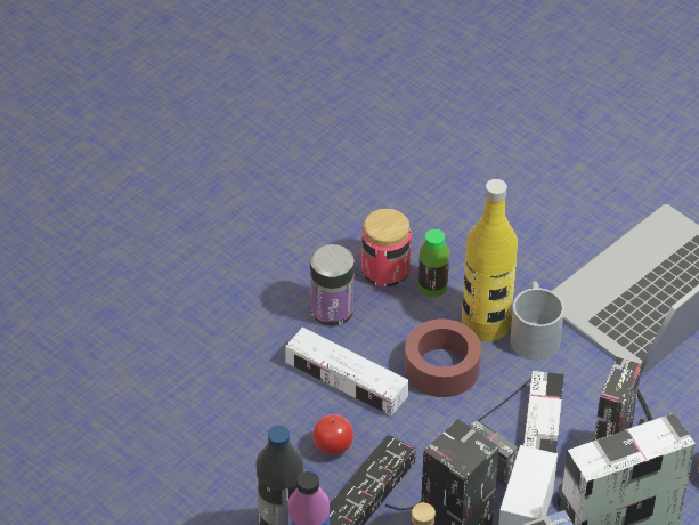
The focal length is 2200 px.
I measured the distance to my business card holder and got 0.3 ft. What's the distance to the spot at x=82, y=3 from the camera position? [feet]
Approximately 12.8 ft
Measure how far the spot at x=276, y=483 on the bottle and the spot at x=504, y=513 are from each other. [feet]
Approximately 1.1 ft
